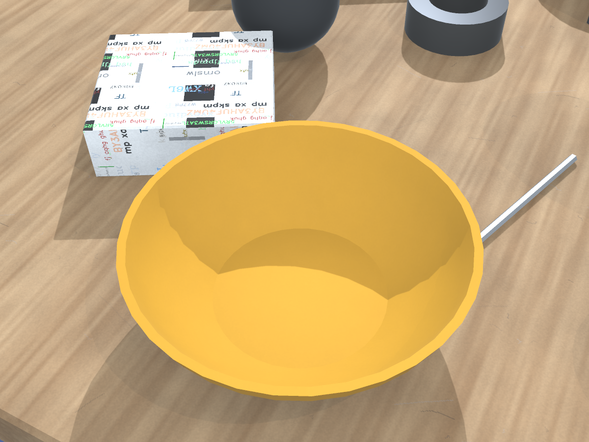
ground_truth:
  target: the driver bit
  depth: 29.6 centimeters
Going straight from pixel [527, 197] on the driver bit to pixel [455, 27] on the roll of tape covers 11.3 centimeters.
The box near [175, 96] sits 30.8 centimeters from the camera.
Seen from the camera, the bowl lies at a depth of 27.3 centimeters.
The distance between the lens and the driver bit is 29.6 centimeters.
